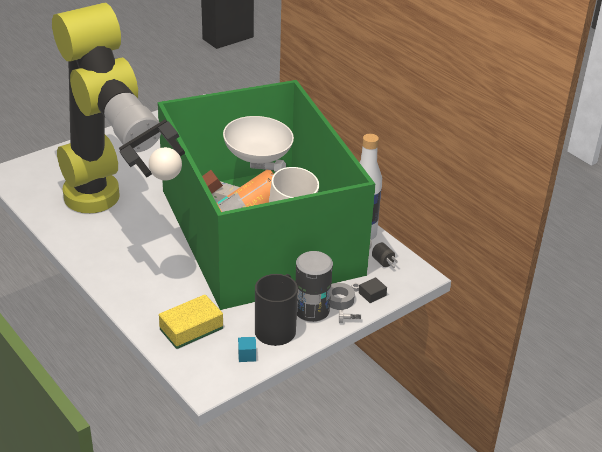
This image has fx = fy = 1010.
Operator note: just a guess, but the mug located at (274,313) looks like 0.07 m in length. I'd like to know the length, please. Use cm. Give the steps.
Depth ~ 181.7 cm
Opposite edges: (276, 273), (276, 345)
Size in the image = 345 - 273 = 72 px
Actual size = depth * size in the image / focal length = 181.7 * 72 / 1010 = 13.0 cm
